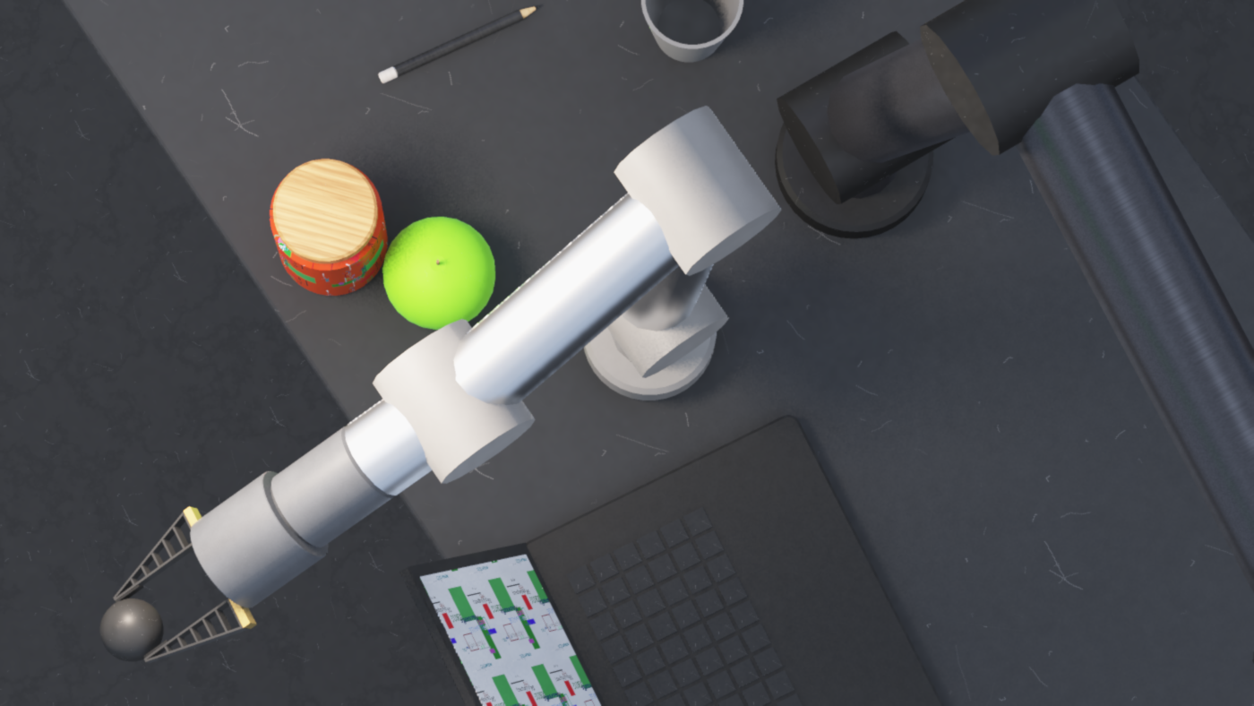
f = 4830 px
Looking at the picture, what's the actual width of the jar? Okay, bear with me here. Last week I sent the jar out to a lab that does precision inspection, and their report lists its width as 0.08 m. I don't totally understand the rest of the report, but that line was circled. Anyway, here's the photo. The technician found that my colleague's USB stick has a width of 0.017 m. 0.08 m wide.
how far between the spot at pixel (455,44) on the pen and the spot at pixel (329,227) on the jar 0.22 m
